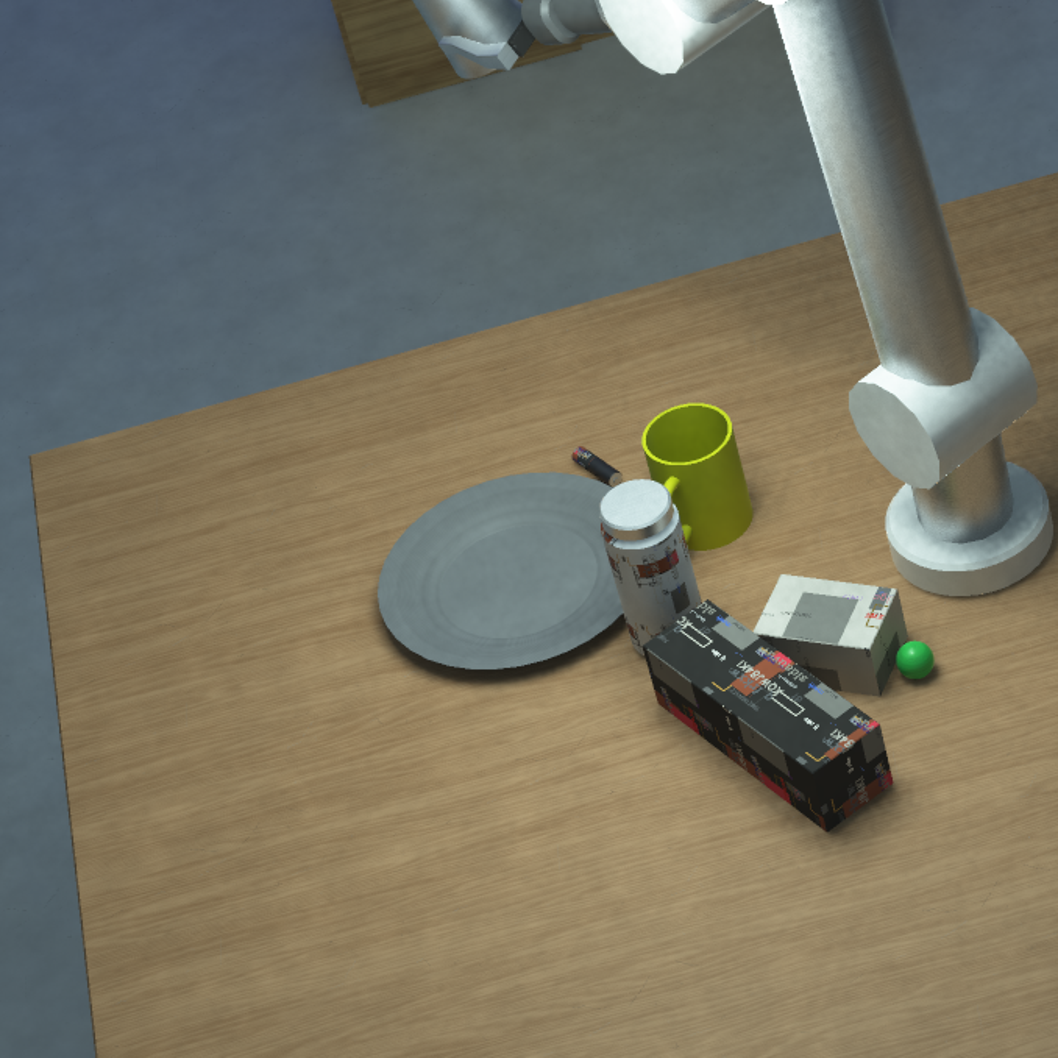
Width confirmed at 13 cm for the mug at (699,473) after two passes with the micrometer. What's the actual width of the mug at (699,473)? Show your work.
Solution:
Real span ≈ 13.0 cm (your figure)
So the width is 13.0 cm.
